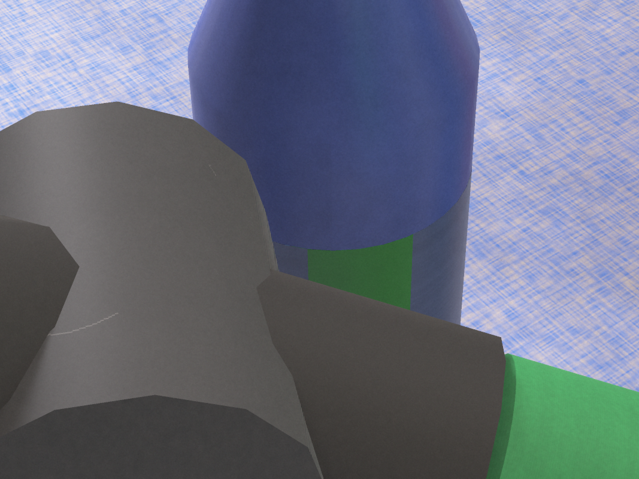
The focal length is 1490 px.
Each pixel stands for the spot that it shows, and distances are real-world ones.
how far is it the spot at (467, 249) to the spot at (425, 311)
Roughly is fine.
about 0.19 metres
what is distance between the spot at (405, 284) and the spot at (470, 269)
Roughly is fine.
about 0.2 metres
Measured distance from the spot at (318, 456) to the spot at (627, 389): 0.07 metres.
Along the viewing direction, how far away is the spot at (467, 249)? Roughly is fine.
about 0.63 metres
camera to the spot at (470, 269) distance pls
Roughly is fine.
about 0.62 metres
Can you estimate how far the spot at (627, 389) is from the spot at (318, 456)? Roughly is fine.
0.07 metres
